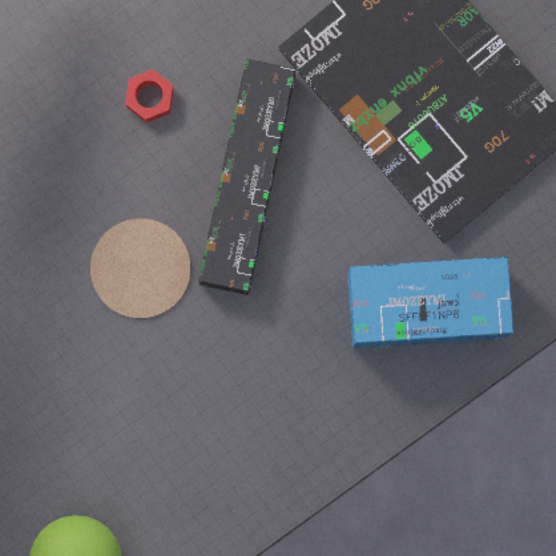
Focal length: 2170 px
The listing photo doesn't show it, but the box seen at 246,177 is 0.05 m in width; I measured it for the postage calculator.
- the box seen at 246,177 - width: 0.05 m
